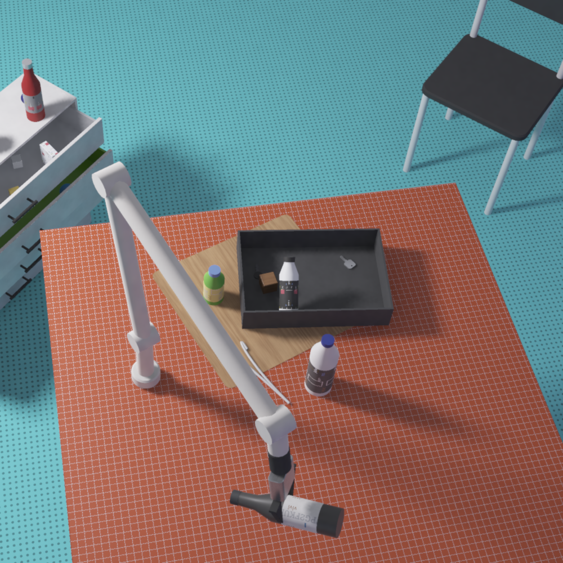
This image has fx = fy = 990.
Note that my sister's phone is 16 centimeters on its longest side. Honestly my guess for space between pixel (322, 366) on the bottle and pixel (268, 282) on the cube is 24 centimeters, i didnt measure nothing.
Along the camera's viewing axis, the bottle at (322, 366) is 231 centimeters out.
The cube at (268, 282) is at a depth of 256 centimeters.
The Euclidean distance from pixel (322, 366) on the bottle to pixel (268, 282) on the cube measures 34 centimeters.
